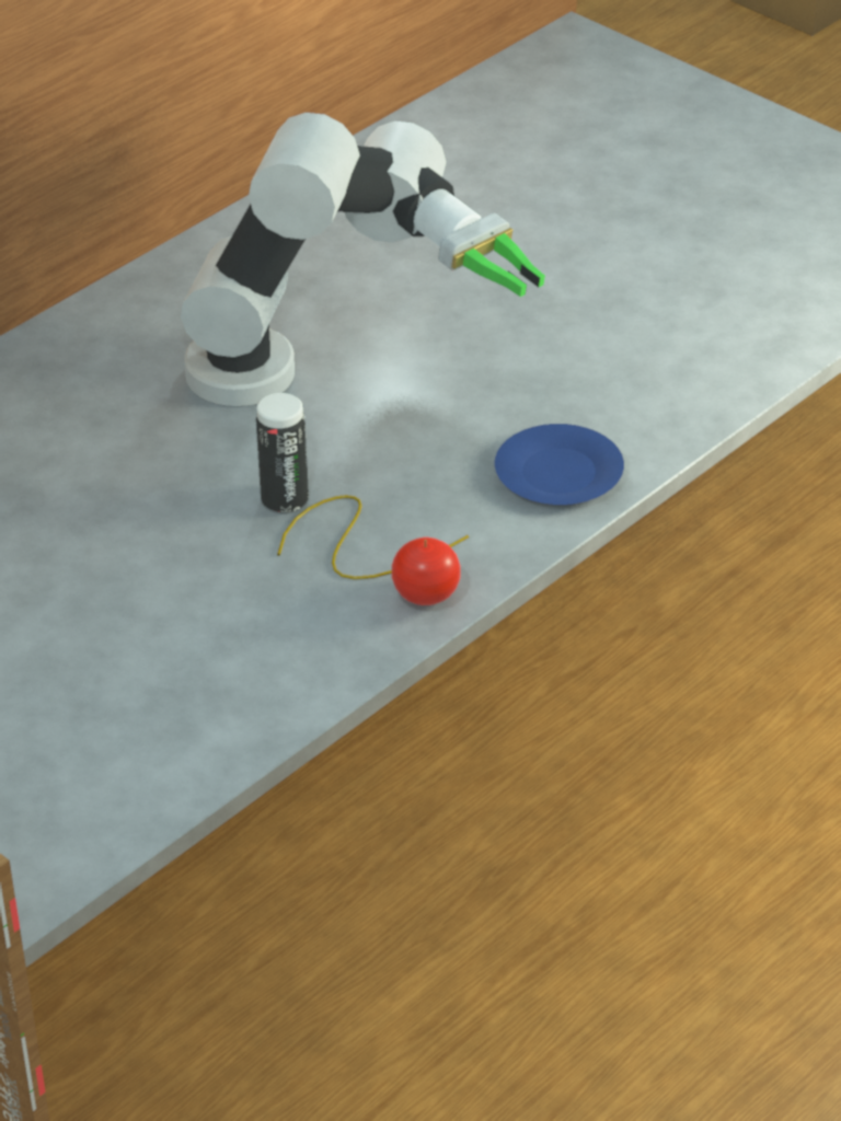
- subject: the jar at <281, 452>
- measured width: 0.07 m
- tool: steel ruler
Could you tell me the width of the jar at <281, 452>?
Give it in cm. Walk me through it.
Actual size ~ 7.0 cm (your figure)
There's nothing to calculate: the width is 7.0 cm.
